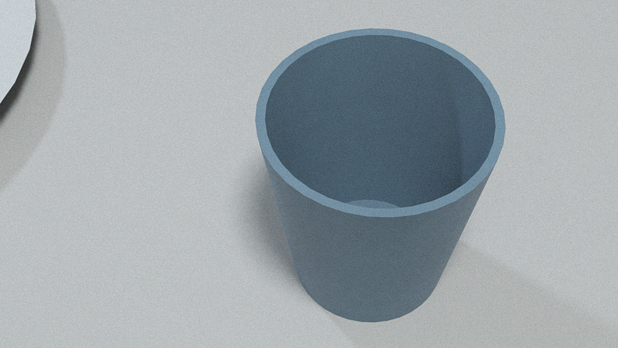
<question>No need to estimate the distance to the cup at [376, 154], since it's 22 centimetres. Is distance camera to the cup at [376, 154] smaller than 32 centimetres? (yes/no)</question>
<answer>yes</answer>
